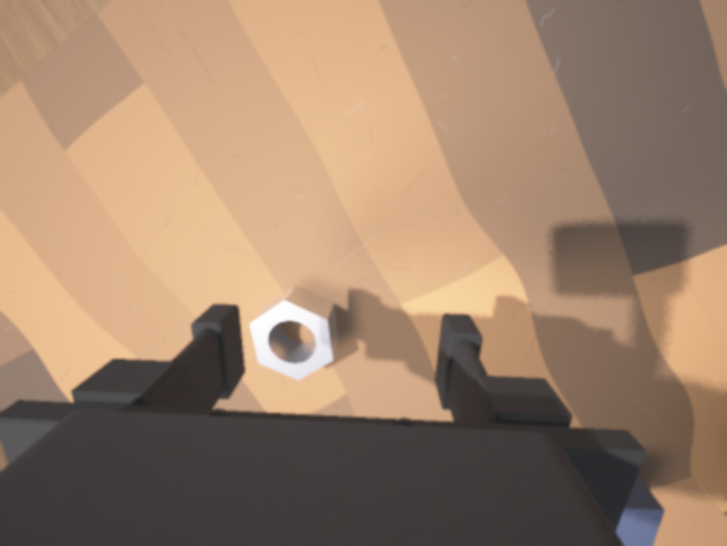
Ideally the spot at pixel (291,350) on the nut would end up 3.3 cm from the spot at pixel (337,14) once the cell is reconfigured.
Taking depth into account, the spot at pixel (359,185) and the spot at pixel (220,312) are 8.8 cm apart.
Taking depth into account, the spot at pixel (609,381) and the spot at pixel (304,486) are 20.1 cm apart.
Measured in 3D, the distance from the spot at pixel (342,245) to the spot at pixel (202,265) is 7.7 cm.
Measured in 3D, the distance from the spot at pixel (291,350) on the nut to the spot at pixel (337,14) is 15.6 cm.
